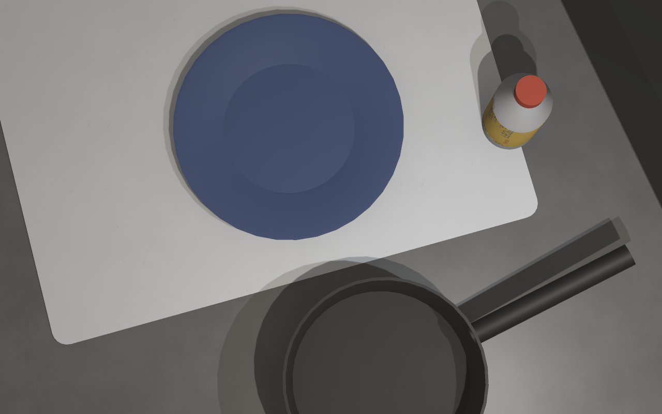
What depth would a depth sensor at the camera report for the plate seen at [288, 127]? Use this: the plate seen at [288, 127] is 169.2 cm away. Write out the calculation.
Distance = 169.2 cm (from the question)
No estimate is needed, so the answer is 169.2 cm.
